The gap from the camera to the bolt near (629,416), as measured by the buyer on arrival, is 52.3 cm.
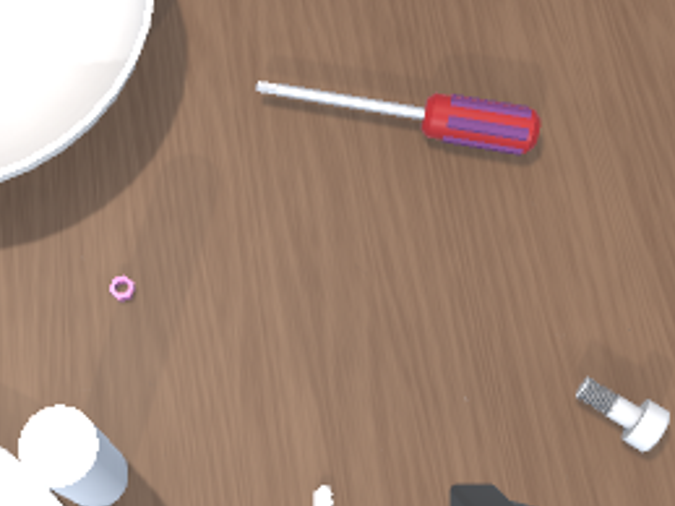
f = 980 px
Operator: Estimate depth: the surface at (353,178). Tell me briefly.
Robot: 57.5 cm from the camera.
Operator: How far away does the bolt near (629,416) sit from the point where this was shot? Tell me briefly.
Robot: That's 52.3 cm.
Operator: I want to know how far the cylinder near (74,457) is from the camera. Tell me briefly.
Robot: 41 cm.
